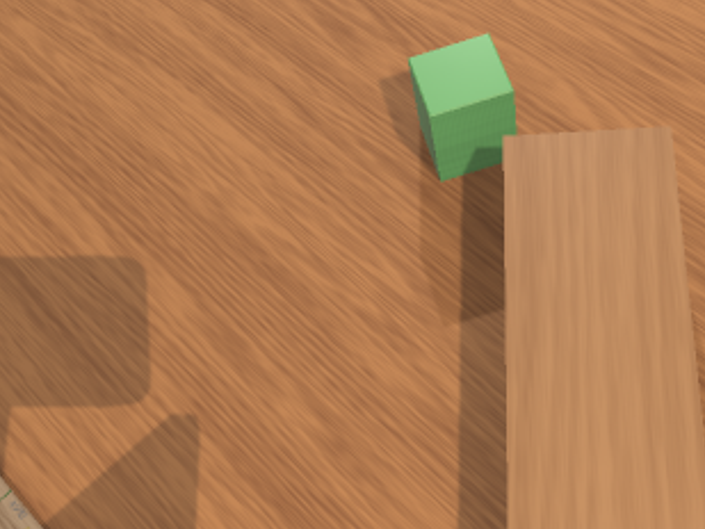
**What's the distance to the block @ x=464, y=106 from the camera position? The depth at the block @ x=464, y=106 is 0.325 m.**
0.325 m

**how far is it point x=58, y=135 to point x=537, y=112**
0.183 m

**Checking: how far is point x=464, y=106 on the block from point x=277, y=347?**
0.098 m

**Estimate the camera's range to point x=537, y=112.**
0.364 m

